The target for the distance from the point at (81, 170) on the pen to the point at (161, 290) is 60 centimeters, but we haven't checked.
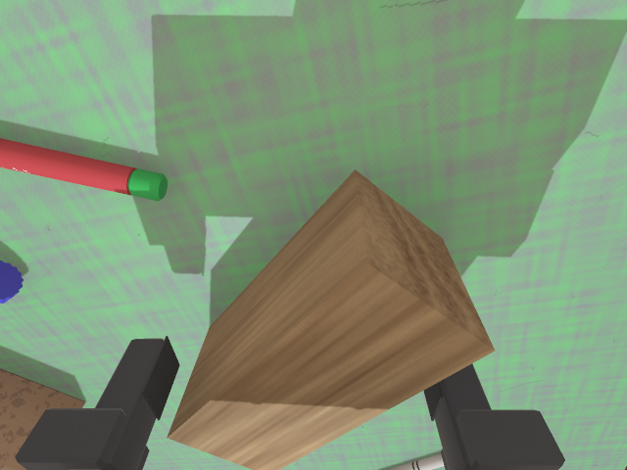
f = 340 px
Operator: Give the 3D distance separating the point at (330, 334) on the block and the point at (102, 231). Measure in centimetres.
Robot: 11.1 centimeters
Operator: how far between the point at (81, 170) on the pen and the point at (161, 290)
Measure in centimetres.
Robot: 6.6 centimeters
